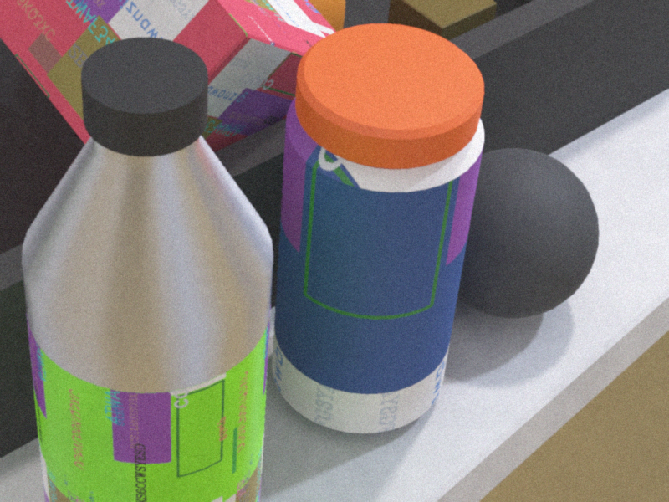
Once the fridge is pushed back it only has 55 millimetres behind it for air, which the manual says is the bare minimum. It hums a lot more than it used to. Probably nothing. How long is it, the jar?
141 millimetres
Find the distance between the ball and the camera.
542 millimetres
